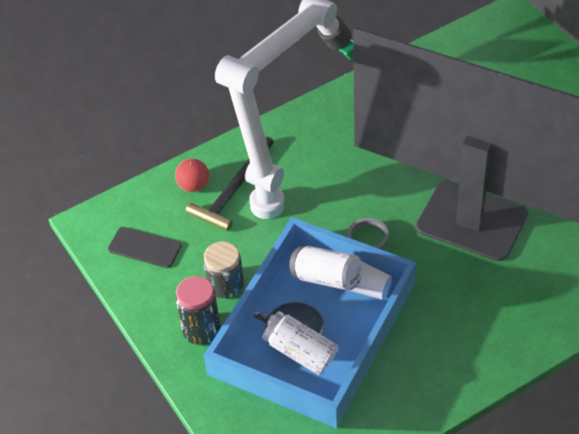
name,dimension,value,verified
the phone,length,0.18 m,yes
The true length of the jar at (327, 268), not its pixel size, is 0.18 m.
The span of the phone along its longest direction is 0.18 m.
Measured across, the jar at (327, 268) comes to 0.08 m.
